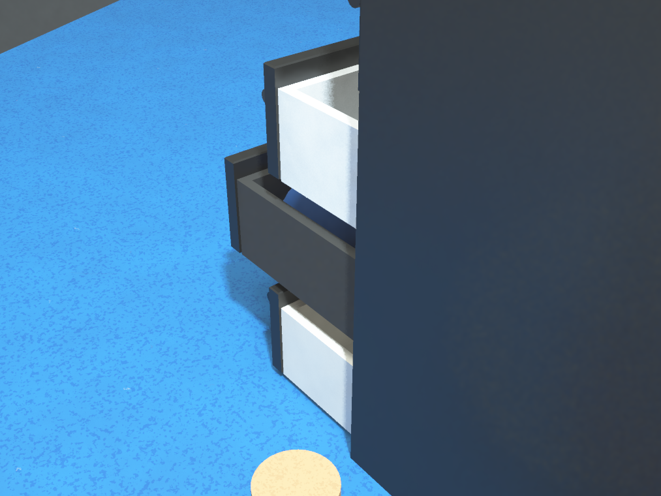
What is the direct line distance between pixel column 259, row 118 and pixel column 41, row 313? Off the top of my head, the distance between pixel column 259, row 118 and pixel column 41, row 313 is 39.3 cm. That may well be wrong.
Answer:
44.4 cm.
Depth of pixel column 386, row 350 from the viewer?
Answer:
49.2 cm.
